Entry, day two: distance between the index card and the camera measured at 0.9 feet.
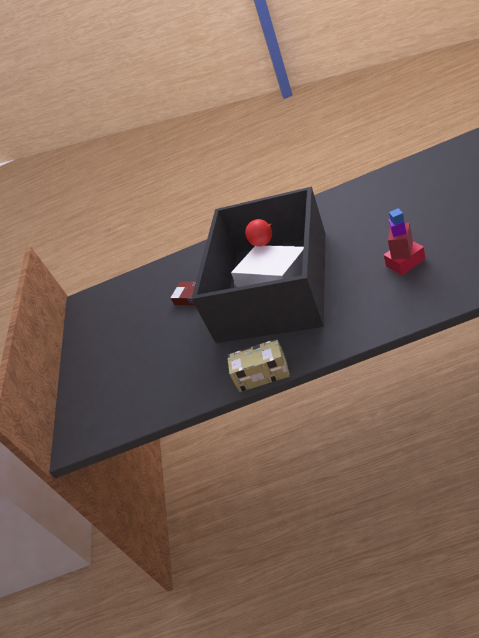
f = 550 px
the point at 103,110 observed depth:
16.5 feet
